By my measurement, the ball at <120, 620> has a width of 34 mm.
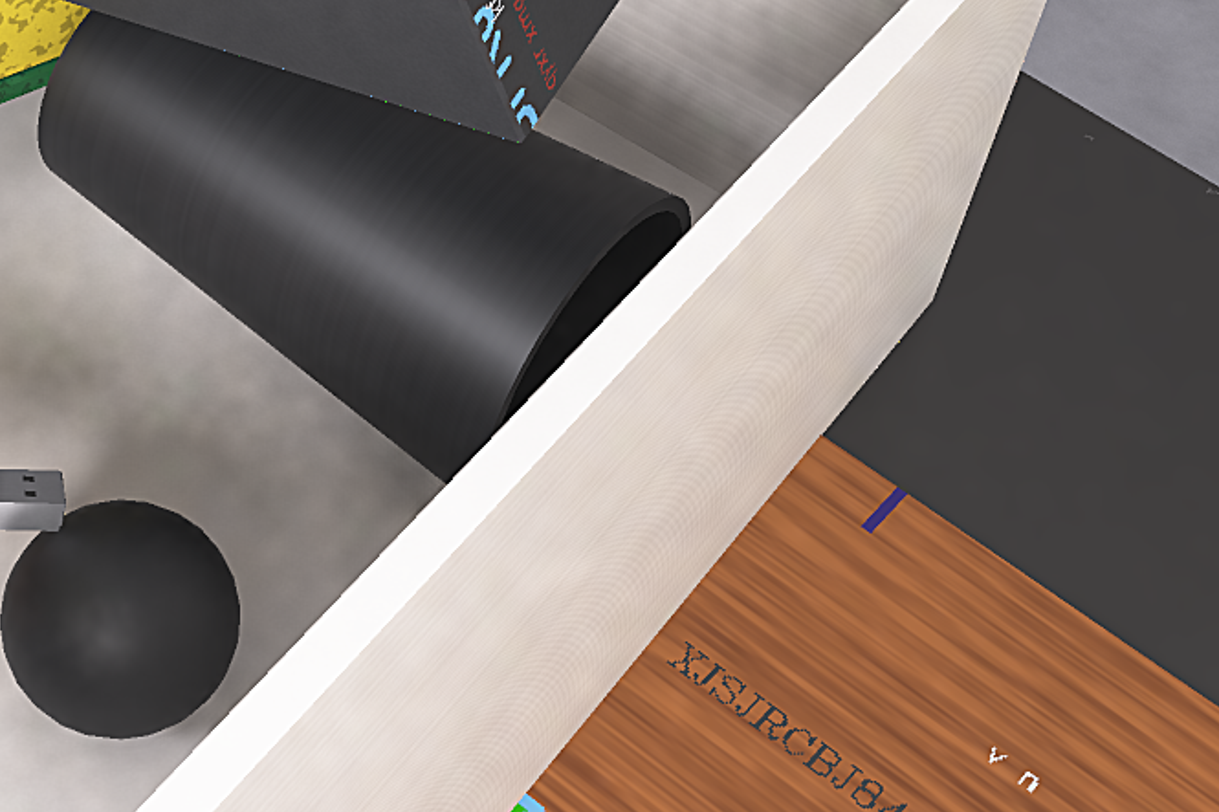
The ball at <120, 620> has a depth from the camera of 348 mm.
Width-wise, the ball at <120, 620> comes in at 34 mm.
